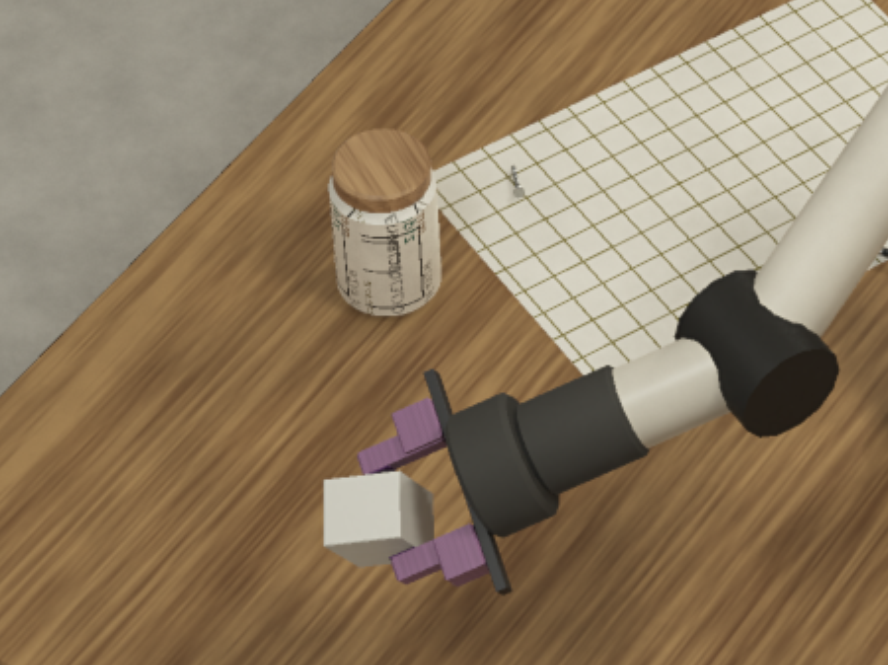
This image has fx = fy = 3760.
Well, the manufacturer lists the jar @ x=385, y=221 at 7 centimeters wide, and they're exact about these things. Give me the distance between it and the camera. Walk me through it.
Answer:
True size ≈ 7.0 cm, as given
Edges: (333, 225), (437, 219)
Size in the image = √((437 - 333)² + (225 - 219)²) = 104 px
Distance from the camera = focal length · true size / size in the image = 3760 · 7.0 / 104 = 253.1 cm
